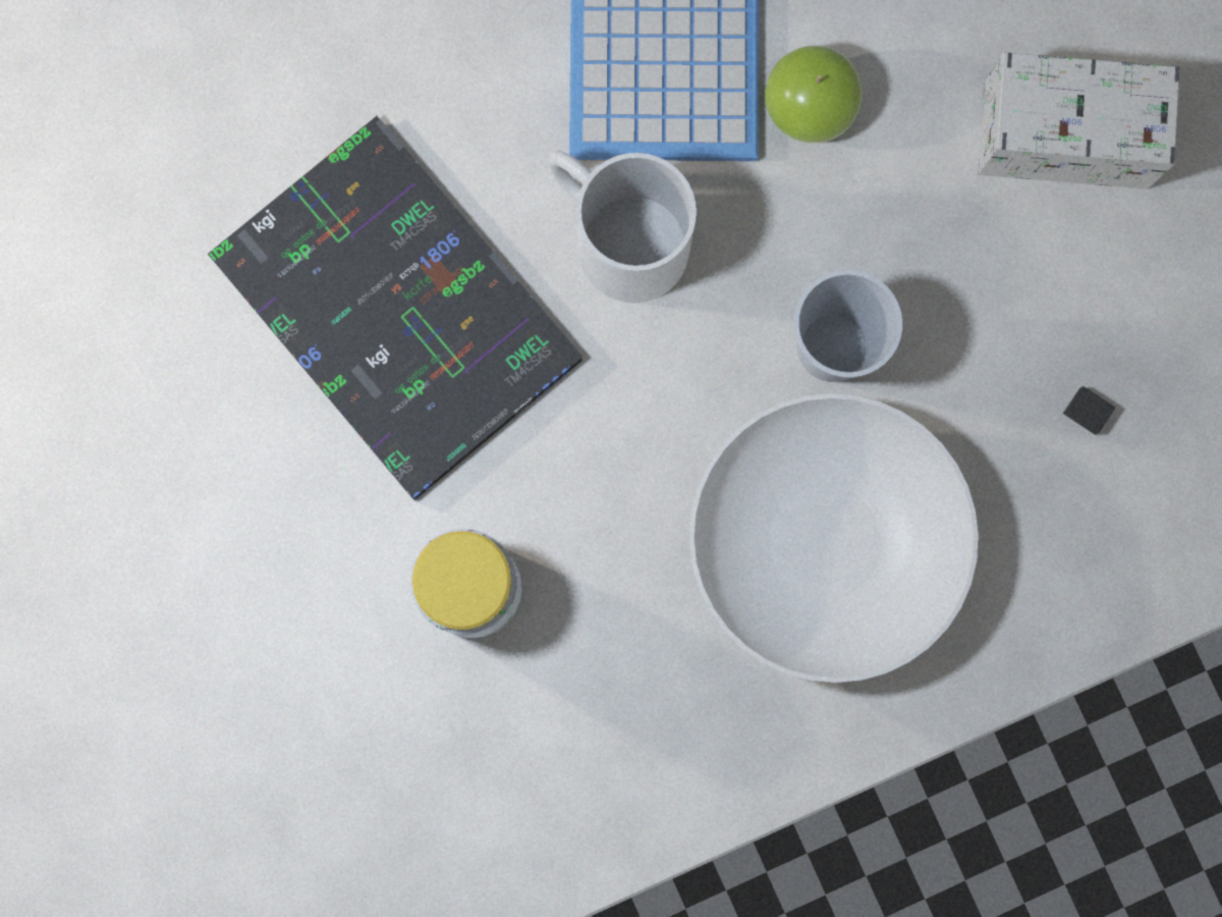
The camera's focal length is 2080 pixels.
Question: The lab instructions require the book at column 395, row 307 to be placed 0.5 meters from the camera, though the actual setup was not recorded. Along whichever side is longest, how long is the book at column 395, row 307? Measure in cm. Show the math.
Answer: Distance from the camera ≈ 141.3 cm
Endpoints: (293, 184), (498, 429)
Size in the image = sqrt((498 - 293)^2 + (429 - 184)^2) = 319 px
Real size = distance from the camera * size in the image / focal length = 141.3 * 319 / 2080 = 21.7 cm
